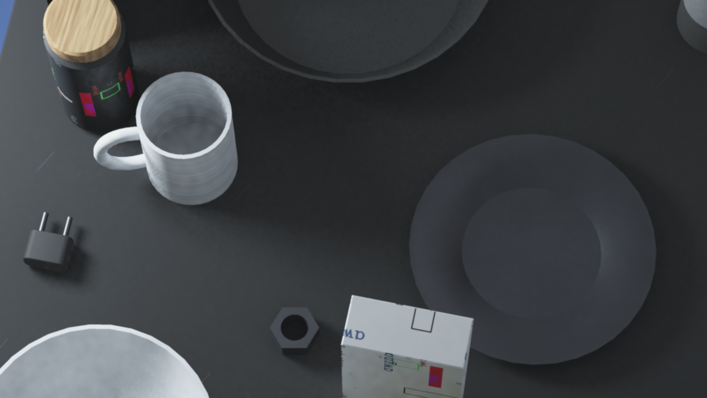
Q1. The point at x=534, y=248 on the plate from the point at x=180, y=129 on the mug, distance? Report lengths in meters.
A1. 0.29 metres

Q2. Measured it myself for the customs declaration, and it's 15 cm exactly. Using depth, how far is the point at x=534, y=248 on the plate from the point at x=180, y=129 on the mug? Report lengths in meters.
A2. 0.15 metres

